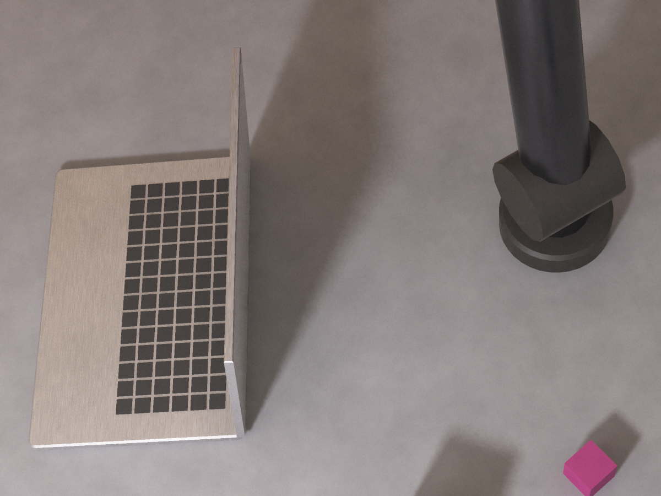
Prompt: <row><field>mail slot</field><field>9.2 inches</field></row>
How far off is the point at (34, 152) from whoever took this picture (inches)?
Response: 55.5 inches

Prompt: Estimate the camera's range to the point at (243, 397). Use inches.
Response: 47 inches

